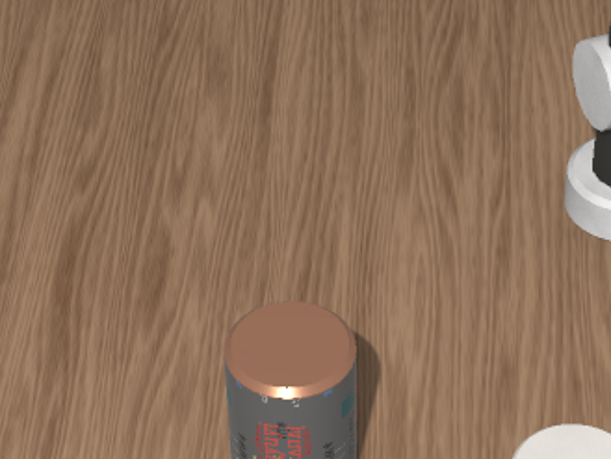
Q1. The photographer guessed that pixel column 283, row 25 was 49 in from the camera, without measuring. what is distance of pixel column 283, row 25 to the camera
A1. 60.4 in

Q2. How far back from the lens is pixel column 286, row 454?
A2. 45.7 in

